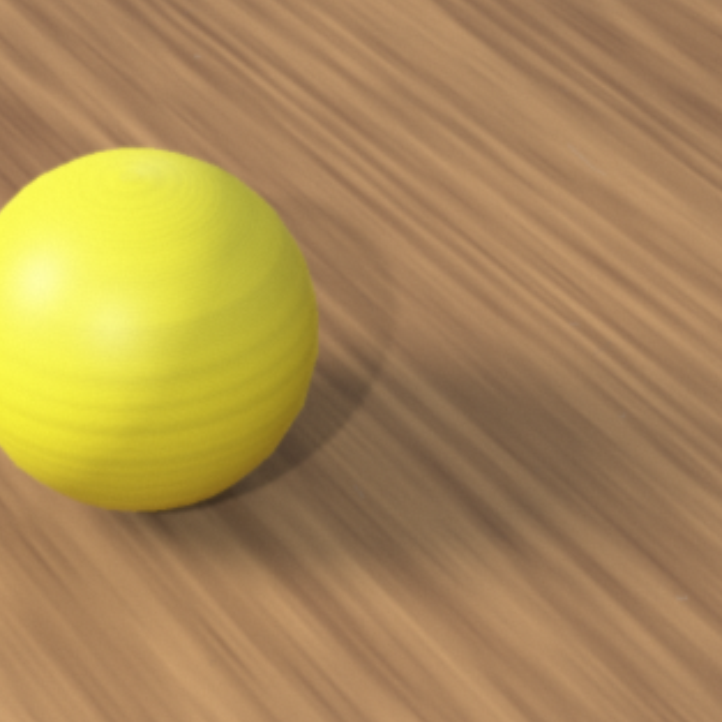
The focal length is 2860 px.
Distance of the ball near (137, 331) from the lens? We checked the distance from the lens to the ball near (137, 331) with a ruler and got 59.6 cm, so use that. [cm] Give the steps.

Depth ≈ 59.6 cm (as stated)
There's nothing to calculate: the depth is 59.6 cm.
